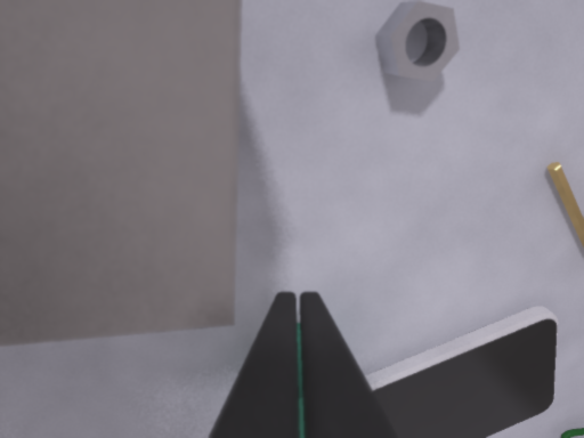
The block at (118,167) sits 6 centimetres from the camera.
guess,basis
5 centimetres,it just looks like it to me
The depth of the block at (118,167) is 6 centimetres.
